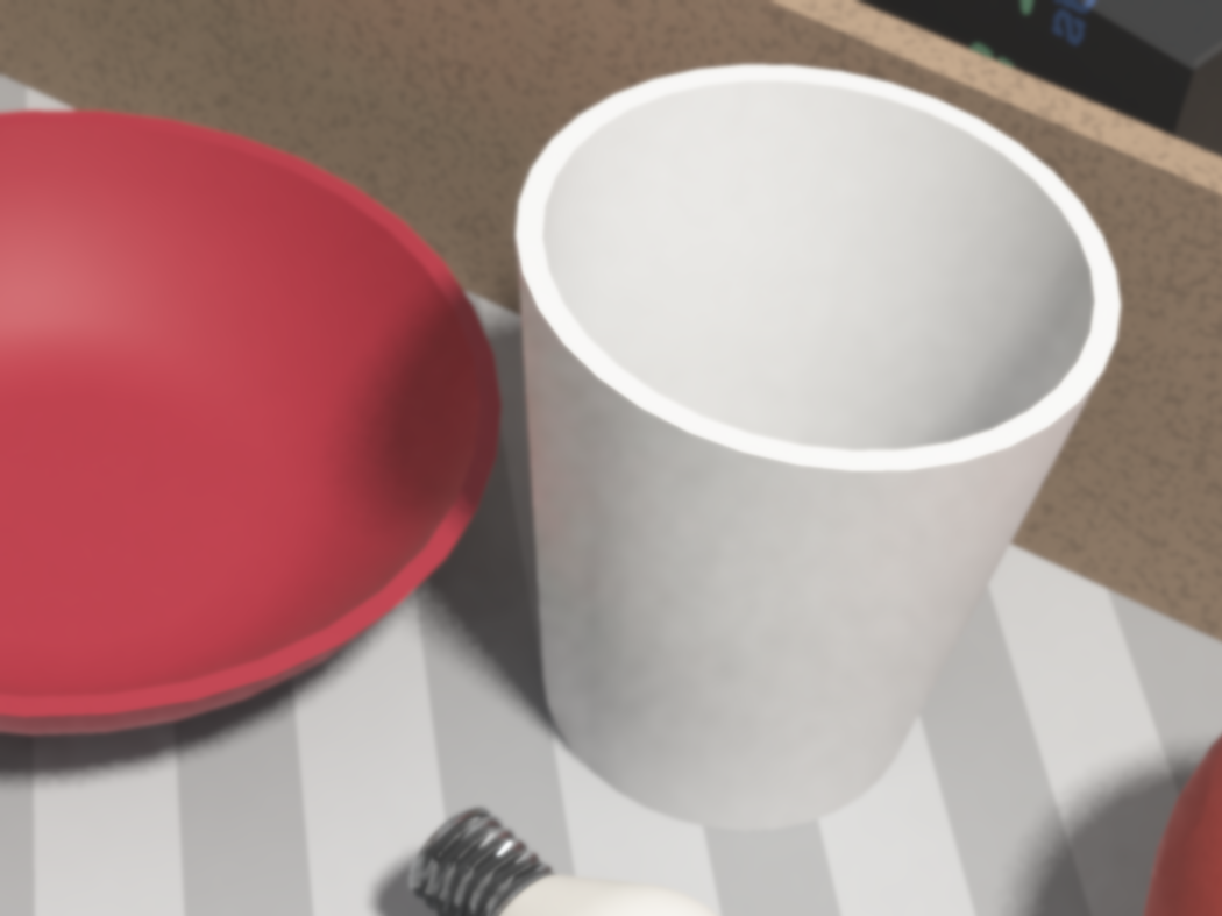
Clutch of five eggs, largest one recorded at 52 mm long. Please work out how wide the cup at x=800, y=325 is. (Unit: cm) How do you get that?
Depth ≈ 35.0 cm
Edge pixels: (531, 461), (1071, 428)
Size in pixels = √((1071 - 531)² + (461 - 428)²) = 541 px
Focal length ≈ 2910 px
True size = depth · size in pixels / focal length = 35.0 · 541 / 2910 = 6.5 cm
